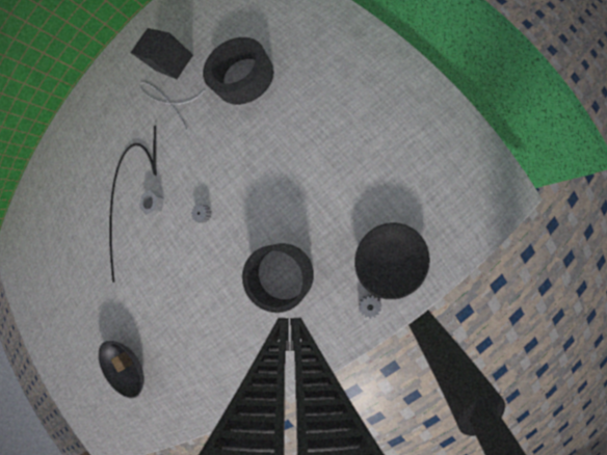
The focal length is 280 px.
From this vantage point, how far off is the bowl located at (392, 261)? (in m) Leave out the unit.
0.381
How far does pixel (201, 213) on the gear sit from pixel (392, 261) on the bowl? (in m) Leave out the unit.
0.293
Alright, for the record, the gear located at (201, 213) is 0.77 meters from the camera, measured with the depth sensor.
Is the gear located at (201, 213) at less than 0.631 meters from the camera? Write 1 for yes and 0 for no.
0
